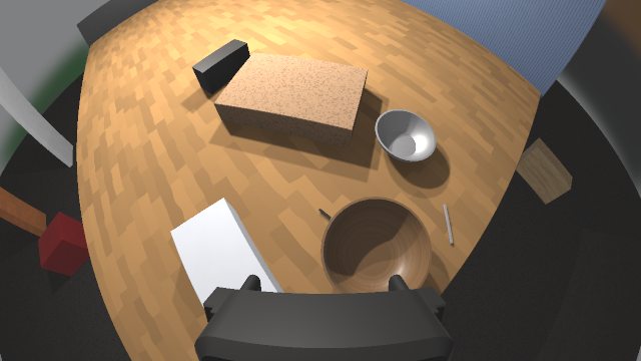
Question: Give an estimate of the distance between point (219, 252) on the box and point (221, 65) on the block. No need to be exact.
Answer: In the real scene, point (219, 252) on the box and point (221, 65) on the block are separated by 36 cm, point to point.

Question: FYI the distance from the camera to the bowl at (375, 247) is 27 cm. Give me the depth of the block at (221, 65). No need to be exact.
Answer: The depth at the block at (221, 65) is 37 cm.

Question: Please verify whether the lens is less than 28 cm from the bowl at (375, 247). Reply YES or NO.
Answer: YES.

